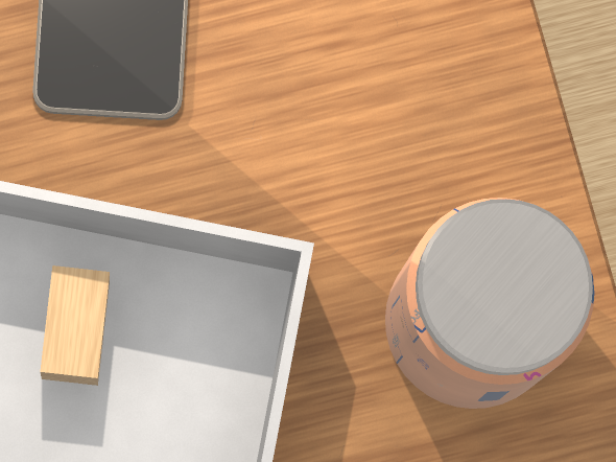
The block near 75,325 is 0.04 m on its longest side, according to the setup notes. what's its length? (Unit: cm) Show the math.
Actual size ≈ 4.0 cm (given)
So the length is 4.0 cm.
